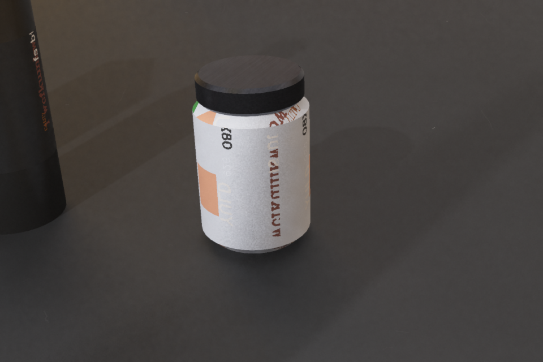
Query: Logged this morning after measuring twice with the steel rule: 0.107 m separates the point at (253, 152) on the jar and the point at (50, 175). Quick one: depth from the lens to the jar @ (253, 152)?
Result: 0.294 m
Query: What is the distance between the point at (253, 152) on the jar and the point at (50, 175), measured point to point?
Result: 0.107 m
